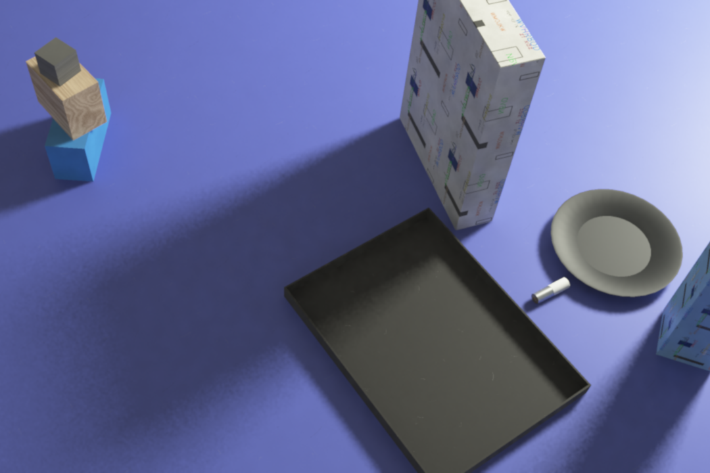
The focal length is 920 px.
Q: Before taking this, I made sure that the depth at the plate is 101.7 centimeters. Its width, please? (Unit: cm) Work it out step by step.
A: Distance from the camera = 101.7 cm (as stated)
Edges: (555, 213), (678, 271)
Size in pixels = √((678 − 555)² + (271 − 213)²) = 136 px
True size = distance from the camera × size in pixels / focal length = 101.7 × 136 / 920 = 15.0 cm
